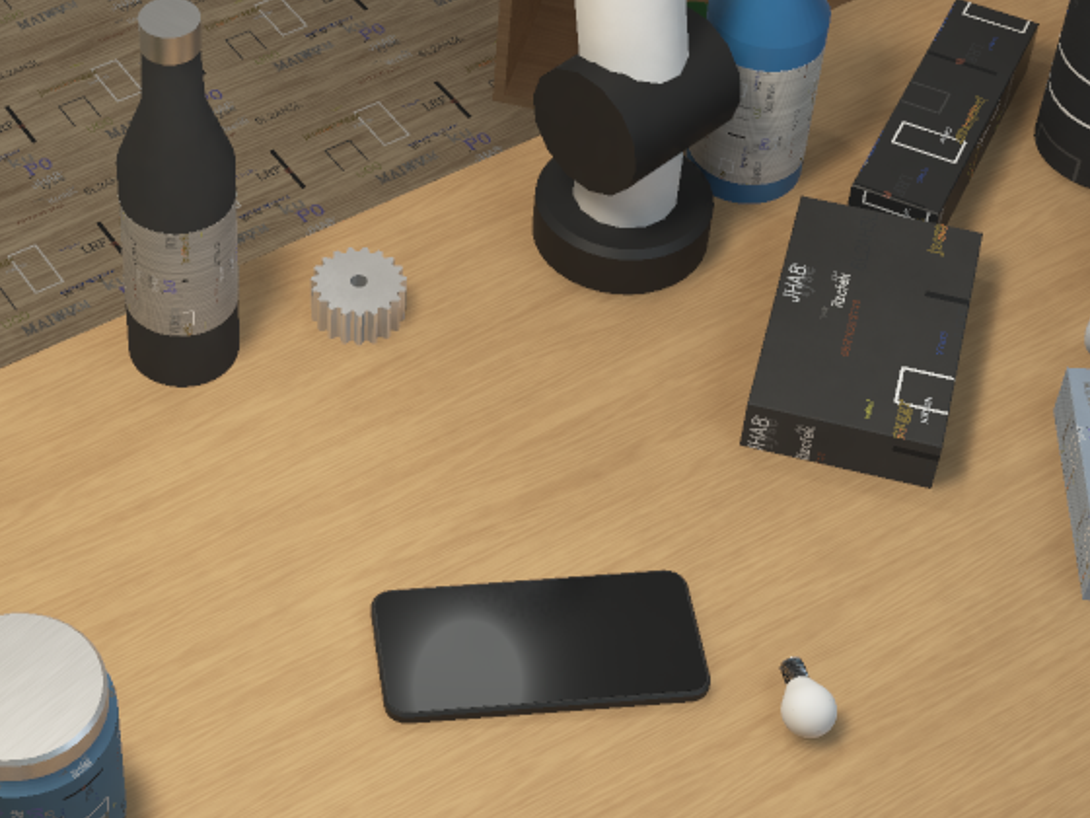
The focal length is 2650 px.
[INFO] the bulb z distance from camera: 4.1 ft
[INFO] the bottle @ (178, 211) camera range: 4.3 ft
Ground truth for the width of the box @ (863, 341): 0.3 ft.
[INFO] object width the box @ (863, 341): 0.3 ft
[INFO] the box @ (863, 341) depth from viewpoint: 4.2 ft
